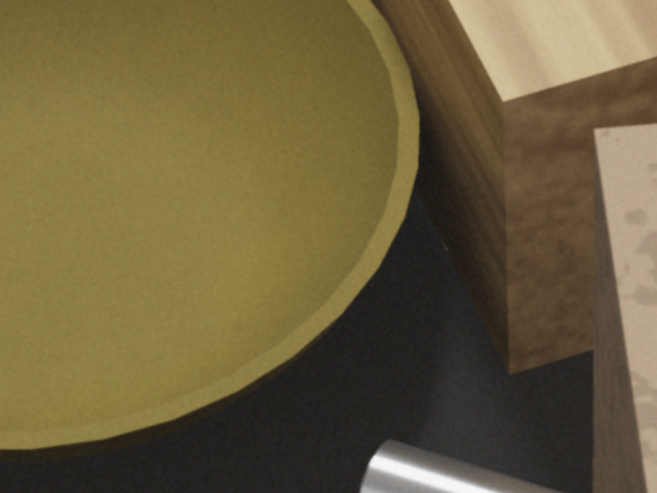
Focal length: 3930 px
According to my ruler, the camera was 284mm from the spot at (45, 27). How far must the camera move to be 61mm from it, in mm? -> It works out to 223mm.
